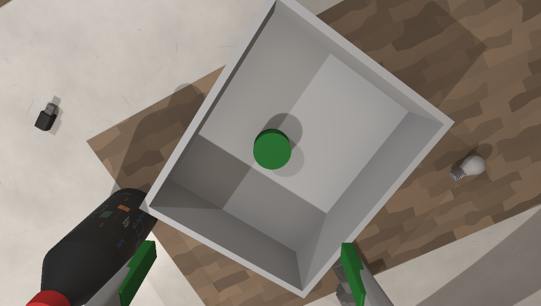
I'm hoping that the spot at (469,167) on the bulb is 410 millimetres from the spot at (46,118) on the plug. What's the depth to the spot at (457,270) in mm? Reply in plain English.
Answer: Relative to the camera, the spot at (457,270) sits at a depth of 444 millimetres.
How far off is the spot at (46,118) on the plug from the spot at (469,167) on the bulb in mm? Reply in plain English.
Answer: Between the spot at (469,167) on the bulb and the spot at (46,118) on the plug, the distance is 509 millimetres.
